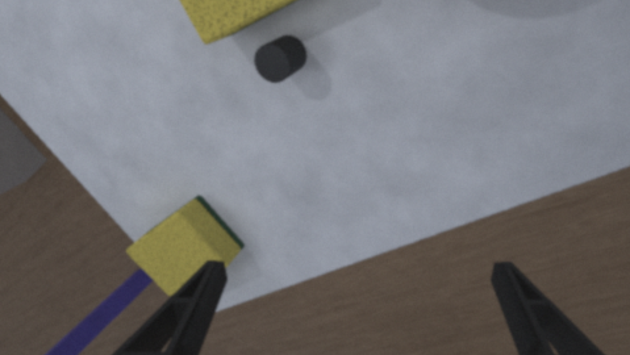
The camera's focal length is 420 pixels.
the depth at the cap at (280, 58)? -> approximately 11 inches
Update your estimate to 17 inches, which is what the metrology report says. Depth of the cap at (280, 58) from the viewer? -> 17 inches
